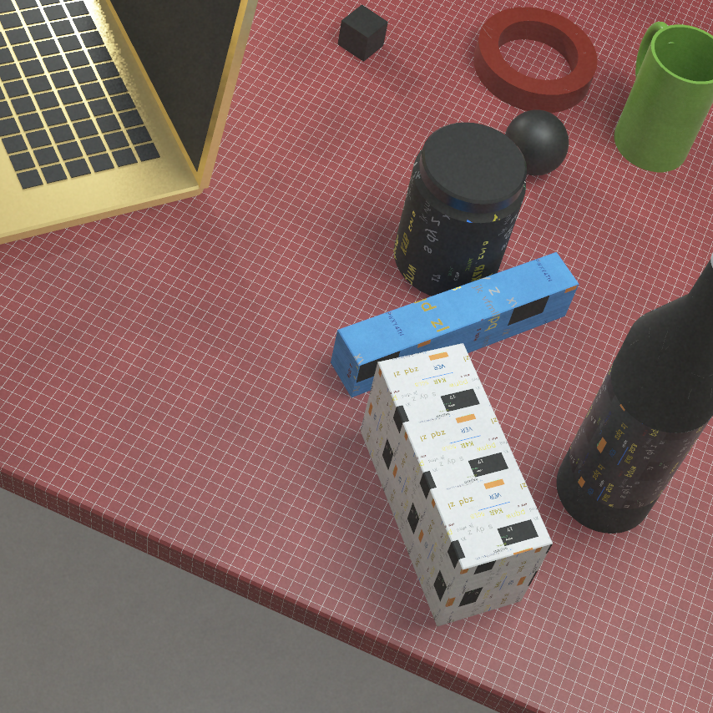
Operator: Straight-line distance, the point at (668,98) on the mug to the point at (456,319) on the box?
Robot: roughly 29 centimetres
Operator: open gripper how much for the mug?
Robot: Close to 7 centimetres.
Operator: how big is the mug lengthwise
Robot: Roughly 13 centimetres.
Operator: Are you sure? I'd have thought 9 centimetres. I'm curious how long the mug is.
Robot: I'd put the mug at 13 centimetres.
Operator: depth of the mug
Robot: The mug sits about 117 centimetres away.
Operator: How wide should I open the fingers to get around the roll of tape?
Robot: 11 centimetres
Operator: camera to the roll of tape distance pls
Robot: Estimated at 124 centimetres.
